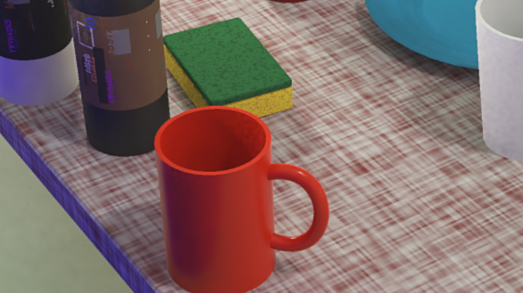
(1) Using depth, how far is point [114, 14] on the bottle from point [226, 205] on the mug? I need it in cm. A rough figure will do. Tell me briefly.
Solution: Point [114, 14] on the bottle and point [226, 205] on the mug are 17 cm apart.
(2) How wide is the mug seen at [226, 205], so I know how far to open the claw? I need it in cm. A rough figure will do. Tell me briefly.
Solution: Width-wise, the mug seen at [226, 205] comes in at 10 cm.
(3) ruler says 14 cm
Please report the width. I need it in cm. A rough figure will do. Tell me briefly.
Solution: For the mug seen at [226, 205], the width is 14 cm.
